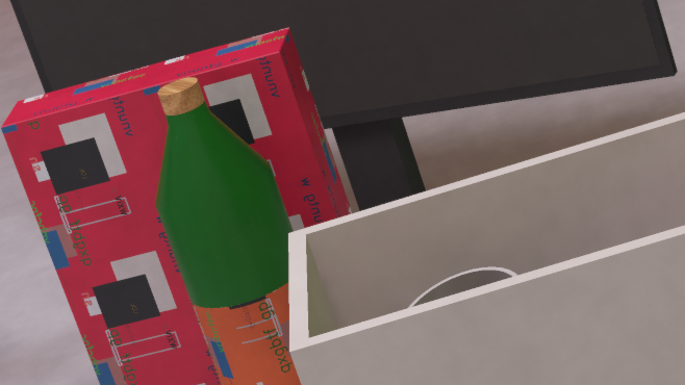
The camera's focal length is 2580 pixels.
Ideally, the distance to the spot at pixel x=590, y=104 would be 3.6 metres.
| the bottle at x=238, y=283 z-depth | 1.8 metres |
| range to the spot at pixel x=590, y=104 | 2.5 metres |
